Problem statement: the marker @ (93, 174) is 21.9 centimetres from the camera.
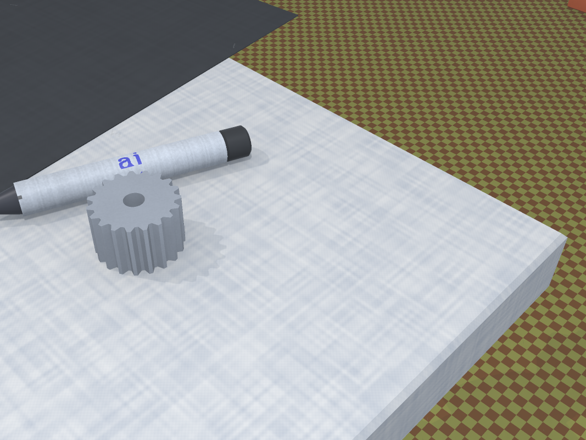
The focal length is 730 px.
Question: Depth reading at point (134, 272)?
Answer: 20.1 centimetres

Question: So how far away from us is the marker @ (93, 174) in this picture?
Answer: 21.9 centimetres

